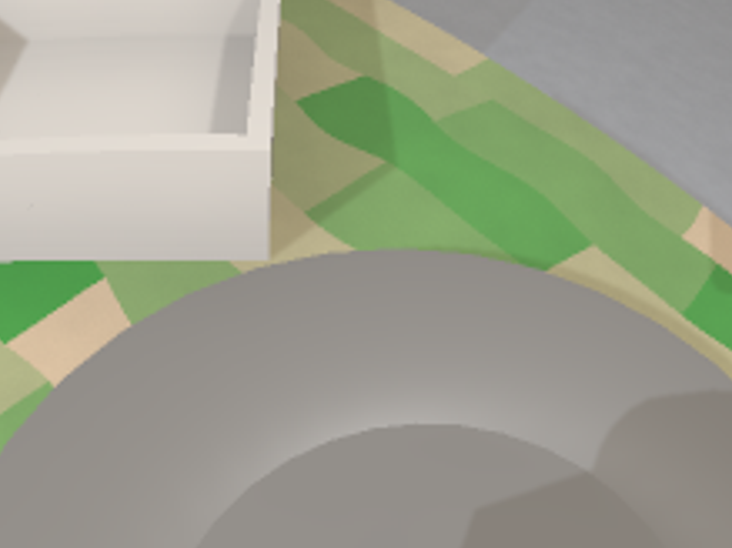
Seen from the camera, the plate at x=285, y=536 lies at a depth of 145mm.
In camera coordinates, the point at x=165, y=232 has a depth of 188mm.
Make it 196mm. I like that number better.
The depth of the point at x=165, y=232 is 188mm.
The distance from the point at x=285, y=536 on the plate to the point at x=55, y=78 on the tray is 190mm.
